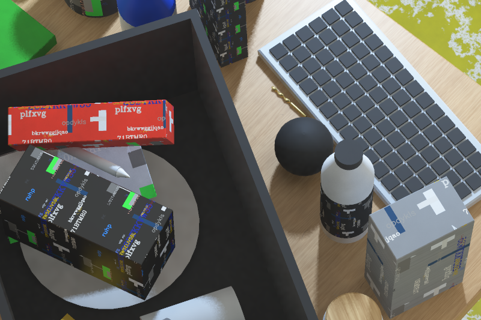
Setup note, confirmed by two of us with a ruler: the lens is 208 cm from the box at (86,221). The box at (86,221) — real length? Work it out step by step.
Distance from the camera = 208.0 cm (given)
Edge pixels: (5, 183), (167, 259)
Apparent span = sqrt((167 - 5)**2 + (259 - 183)**2) = 179 px
Focal length ~ 2000 px
True span = distance from the camera * apparent span / focal length = 208.0 * 179 / 2000 = 18.6 cm
